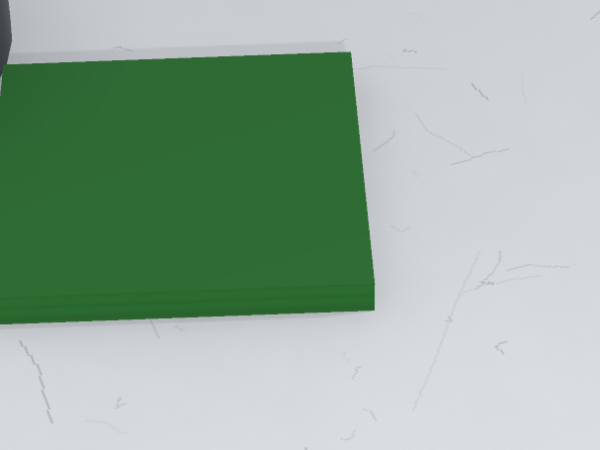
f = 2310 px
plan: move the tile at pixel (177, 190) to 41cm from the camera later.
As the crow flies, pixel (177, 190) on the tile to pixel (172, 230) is 1.6cm.
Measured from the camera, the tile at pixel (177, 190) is 58.3cm away.
